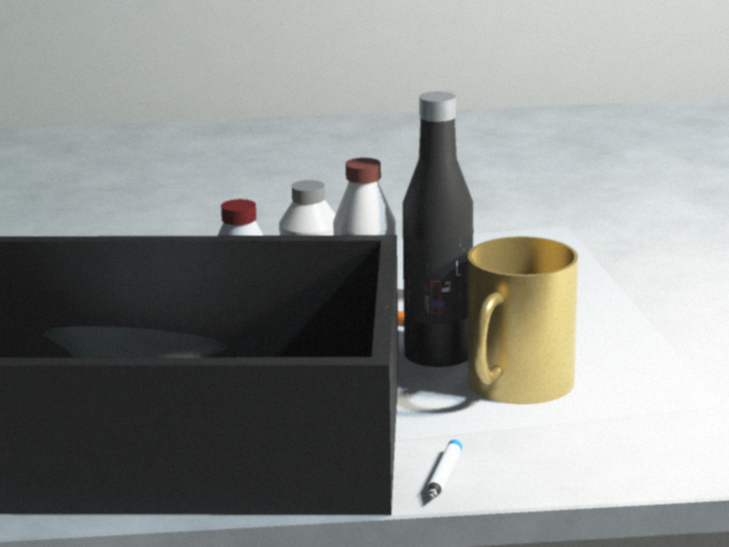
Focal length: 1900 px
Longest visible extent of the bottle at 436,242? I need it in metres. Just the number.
0.24

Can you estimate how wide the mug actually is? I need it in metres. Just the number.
0.09

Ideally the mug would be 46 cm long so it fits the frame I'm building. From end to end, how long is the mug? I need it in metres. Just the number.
0.14

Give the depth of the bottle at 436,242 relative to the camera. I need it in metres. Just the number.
1.57

